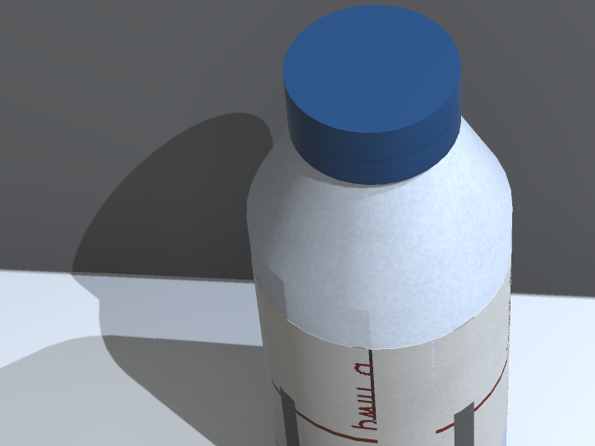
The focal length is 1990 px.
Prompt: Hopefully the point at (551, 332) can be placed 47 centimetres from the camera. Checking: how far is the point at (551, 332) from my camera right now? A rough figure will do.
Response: 44 centimetres.

